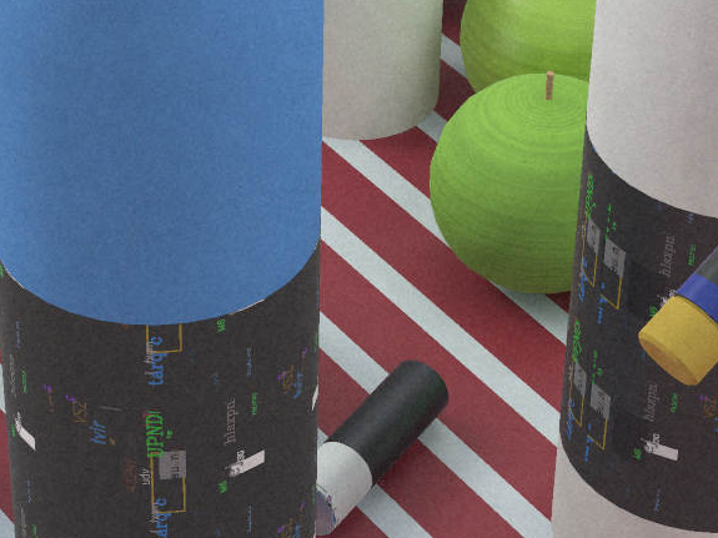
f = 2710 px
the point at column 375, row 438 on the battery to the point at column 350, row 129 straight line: 19 centimeters
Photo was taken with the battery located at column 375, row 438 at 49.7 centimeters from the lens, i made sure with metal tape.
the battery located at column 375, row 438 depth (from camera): 49.7 centimeters
